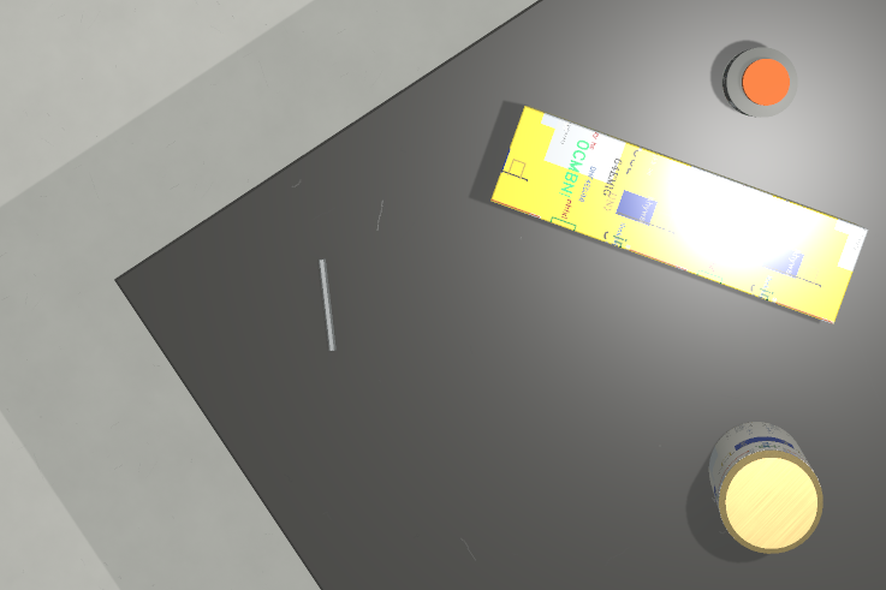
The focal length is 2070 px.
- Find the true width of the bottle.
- It measures about 5 centimeters.
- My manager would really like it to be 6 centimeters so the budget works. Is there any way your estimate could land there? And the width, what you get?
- Looks like 5 centimeters.
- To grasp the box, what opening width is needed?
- 7 centimeters, roughly.
